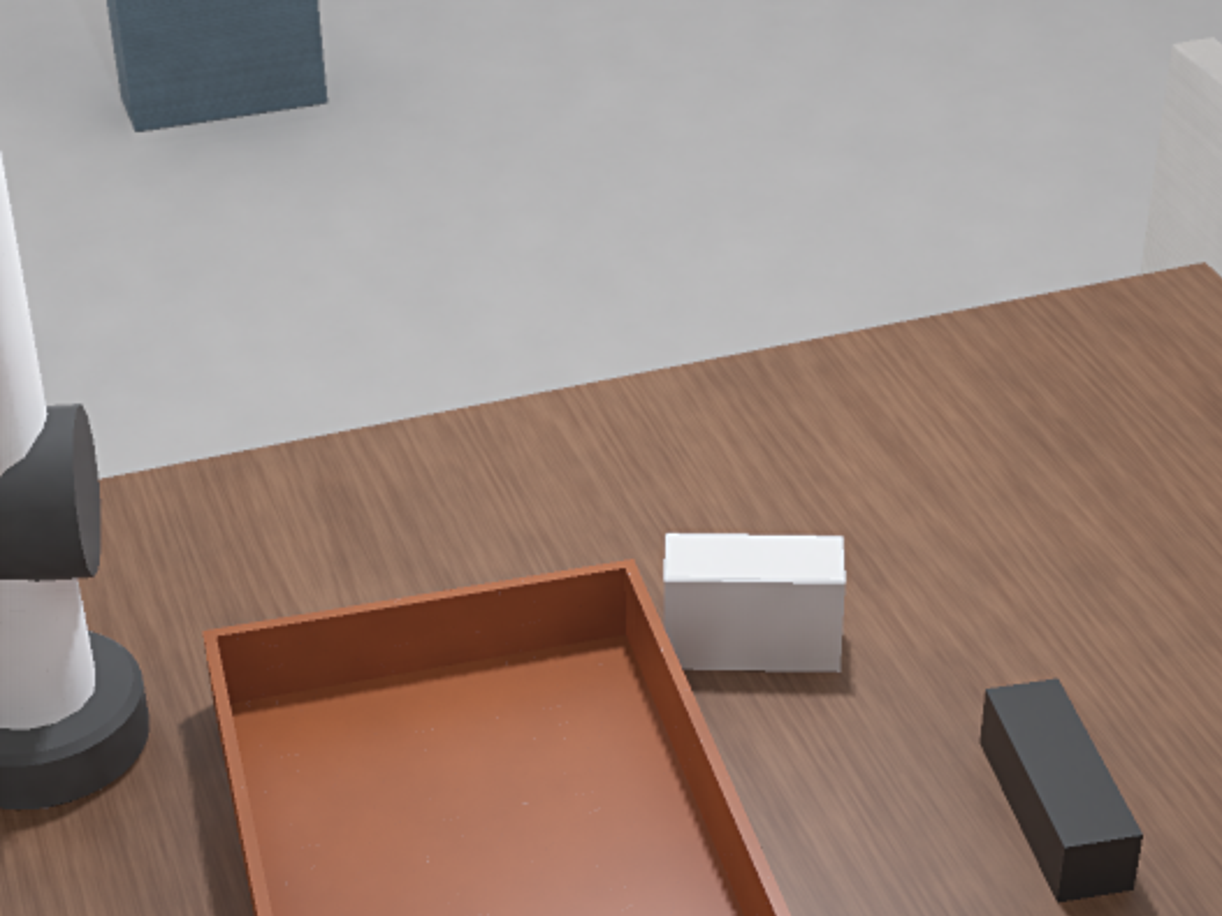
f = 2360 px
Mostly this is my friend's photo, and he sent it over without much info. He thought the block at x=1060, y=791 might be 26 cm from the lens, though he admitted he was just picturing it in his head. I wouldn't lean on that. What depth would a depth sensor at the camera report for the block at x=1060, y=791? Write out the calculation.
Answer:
Real size ≈ 4.7 cm
Opposite edges: (1015, 811), (1104, 767)
Size in the image = √((1104 - 1015)² + (811 - 767)²) = 99 px
Depth = focal length · real size / size in the image = 2360 · 4.7 / 99 = 112.0 cm
